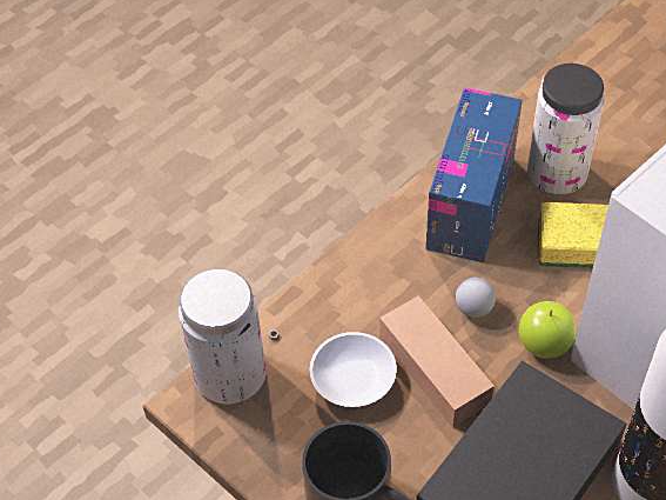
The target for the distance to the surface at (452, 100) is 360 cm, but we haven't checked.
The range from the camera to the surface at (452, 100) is 262 cm.
